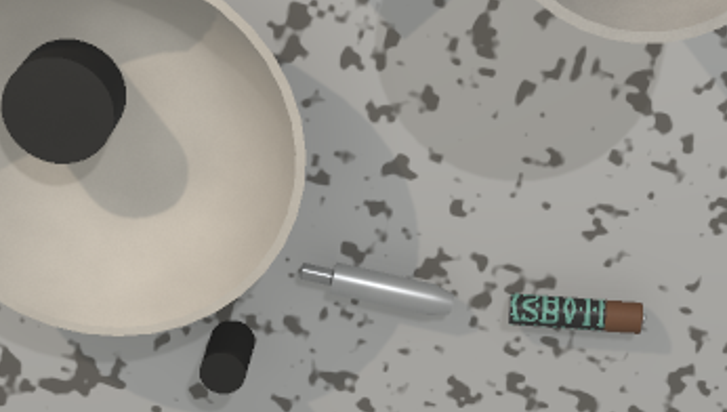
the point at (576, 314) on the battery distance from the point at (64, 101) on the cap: 177 millimetres.
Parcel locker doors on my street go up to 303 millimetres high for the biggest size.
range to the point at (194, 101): 556 millimetres.
